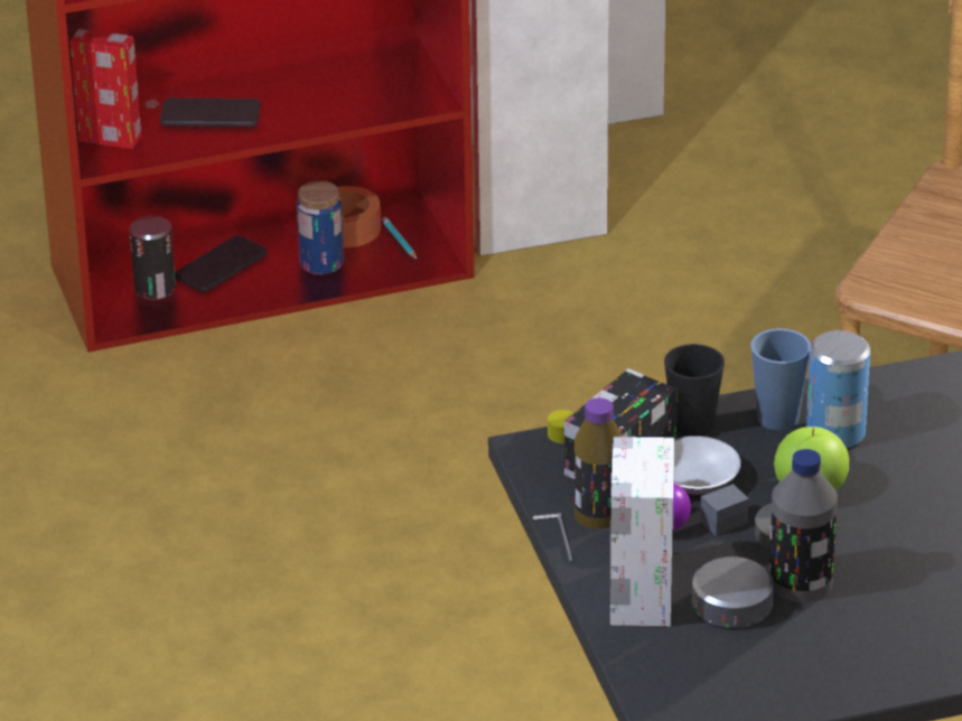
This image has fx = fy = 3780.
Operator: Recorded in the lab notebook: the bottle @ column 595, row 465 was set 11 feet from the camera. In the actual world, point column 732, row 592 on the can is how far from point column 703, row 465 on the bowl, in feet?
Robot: 0.7
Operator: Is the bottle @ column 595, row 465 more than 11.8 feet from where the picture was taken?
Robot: no
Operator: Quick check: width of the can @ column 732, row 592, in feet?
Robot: 0.2
